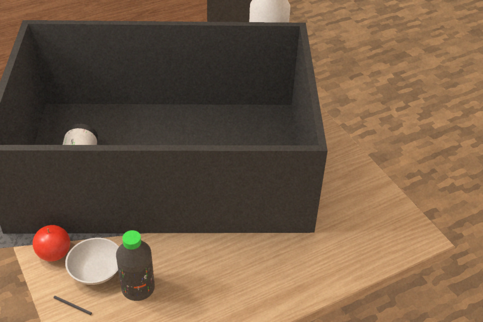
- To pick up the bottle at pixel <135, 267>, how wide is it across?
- about 5.7 cm
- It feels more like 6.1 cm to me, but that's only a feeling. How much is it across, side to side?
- about 5.7 cm
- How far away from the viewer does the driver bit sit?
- about 119.1 cm
